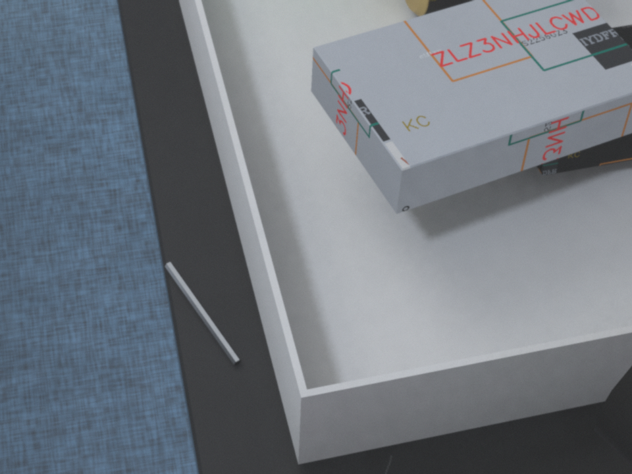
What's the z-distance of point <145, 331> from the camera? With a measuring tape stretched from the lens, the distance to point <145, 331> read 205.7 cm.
205.7 cm
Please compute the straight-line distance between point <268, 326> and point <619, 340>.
23.5 cm
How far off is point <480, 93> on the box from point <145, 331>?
122.8 cm
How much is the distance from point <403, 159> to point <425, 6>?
25.4 cm
